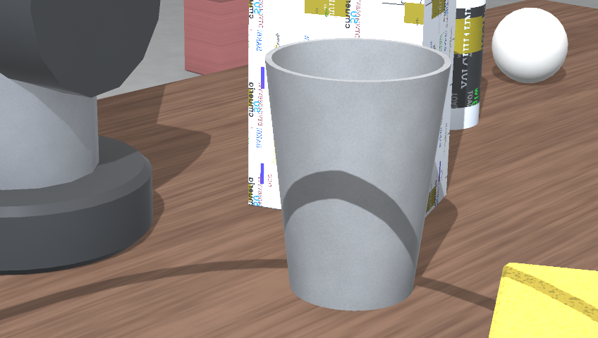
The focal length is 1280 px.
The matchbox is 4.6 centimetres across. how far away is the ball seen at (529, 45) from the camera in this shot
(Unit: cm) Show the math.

True size ≈ 5.6 cm
Edge pixels: (495, 62), (563, 28)
Size in pixels = sqrt((563 - 495)^2 + (62 - 28)^2) = 76 px
Distance = focal length * true size / size in pixels = 1280 * 5.6 / 76 = 94.3 cm
